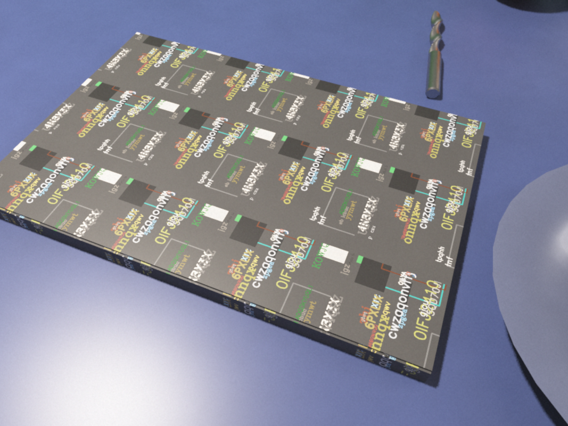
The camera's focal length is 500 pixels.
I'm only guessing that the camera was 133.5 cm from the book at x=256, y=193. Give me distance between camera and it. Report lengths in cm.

25.2

